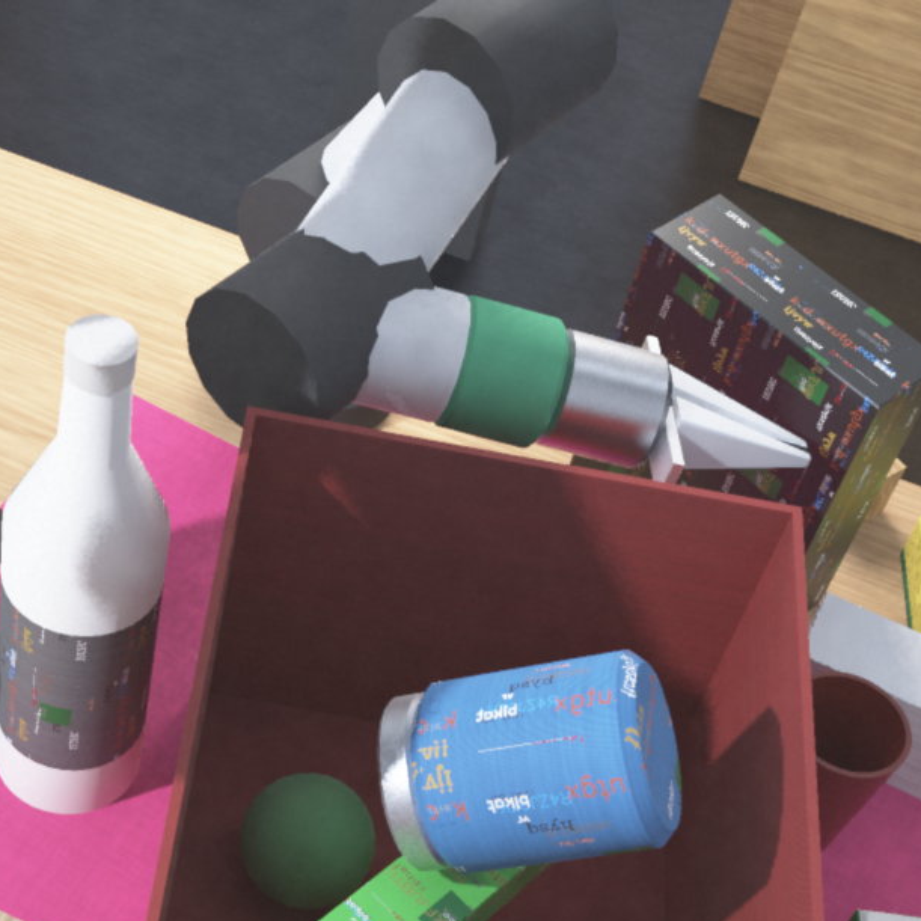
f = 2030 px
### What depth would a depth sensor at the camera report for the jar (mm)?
800 mm

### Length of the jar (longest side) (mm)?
122 mm

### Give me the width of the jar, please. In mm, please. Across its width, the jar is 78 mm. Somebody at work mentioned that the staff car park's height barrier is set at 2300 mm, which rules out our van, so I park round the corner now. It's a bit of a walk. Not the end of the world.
78 mm

